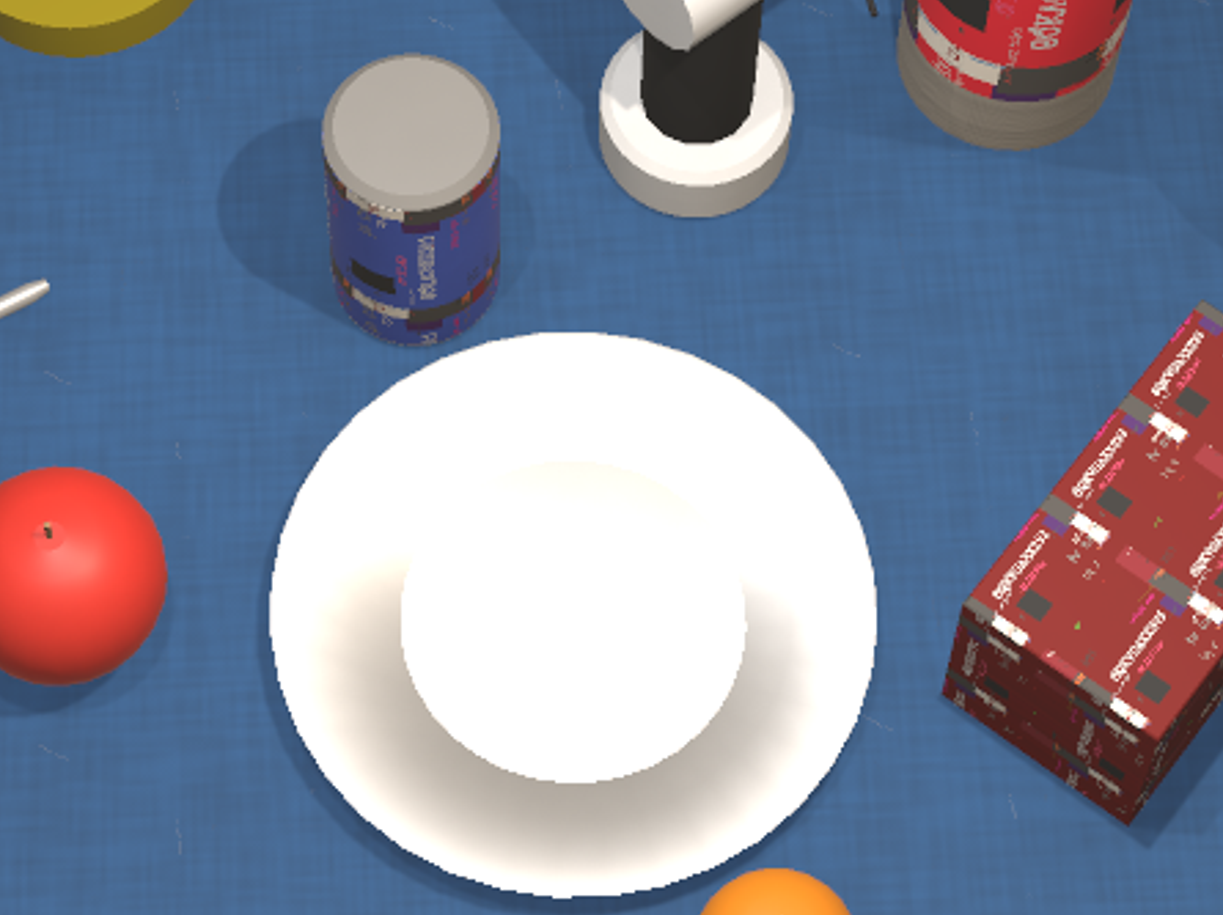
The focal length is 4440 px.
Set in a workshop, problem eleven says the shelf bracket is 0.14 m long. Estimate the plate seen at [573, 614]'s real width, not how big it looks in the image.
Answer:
around 0.22 m
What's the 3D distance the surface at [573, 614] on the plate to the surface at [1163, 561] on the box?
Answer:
around 0.23 m
